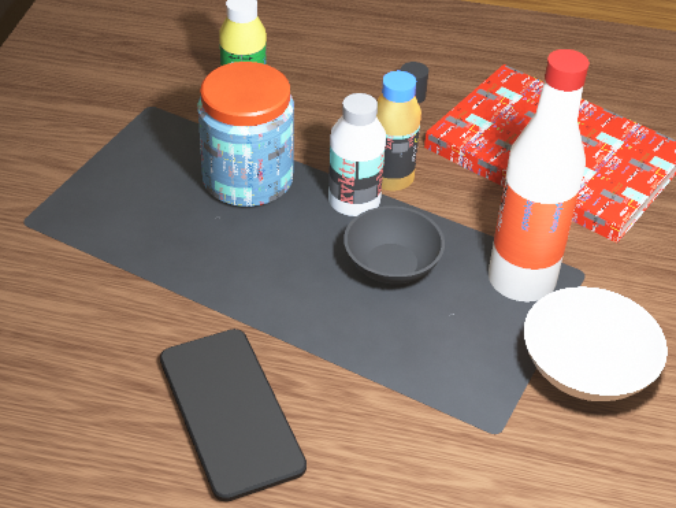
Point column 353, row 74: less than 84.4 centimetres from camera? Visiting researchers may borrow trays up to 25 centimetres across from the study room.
No
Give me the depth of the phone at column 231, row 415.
87.7 centimetres
